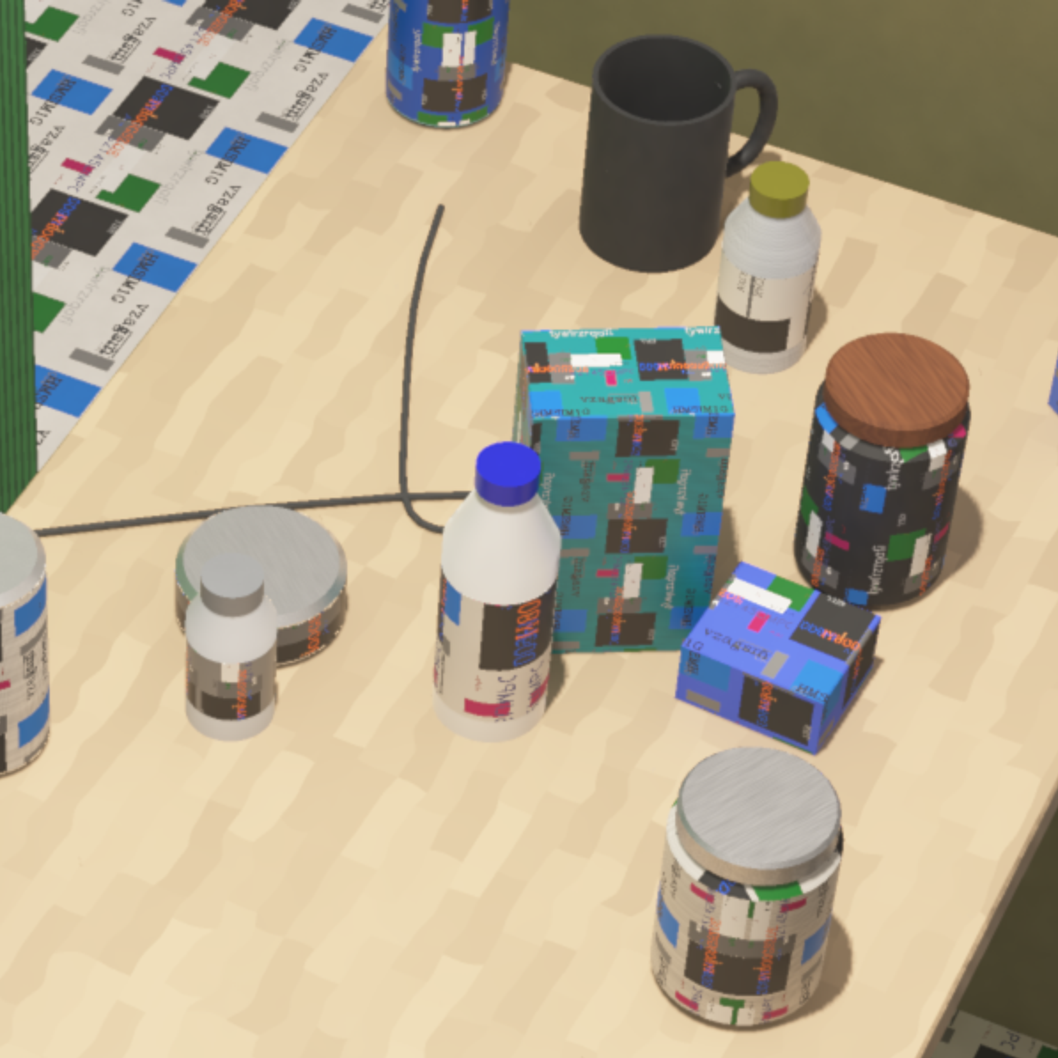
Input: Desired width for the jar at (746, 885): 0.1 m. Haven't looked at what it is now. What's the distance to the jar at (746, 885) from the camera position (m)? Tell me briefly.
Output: Depth: 1.89 meters.
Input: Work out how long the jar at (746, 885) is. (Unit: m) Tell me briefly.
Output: 0.13 meters, roughly.
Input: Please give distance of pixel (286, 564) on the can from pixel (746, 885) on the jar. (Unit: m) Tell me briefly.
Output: That's roughly 0.33 meters.
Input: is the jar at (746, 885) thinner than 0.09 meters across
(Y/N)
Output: Y
